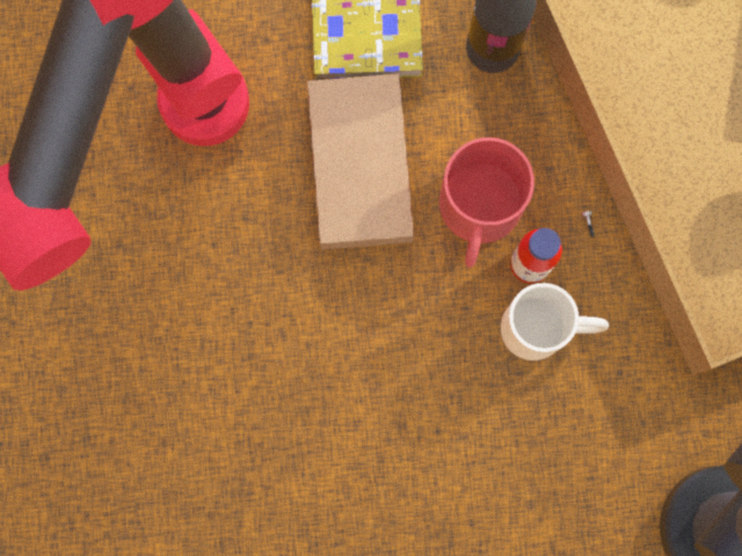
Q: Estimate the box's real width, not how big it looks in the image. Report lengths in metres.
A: 0.1
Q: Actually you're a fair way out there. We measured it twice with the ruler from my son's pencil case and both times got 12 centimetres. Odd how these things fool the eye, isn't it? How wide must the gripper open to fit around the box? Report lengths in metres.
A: 0.12
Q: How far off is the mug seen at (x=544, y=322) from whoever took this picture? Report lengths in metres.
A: 1.68
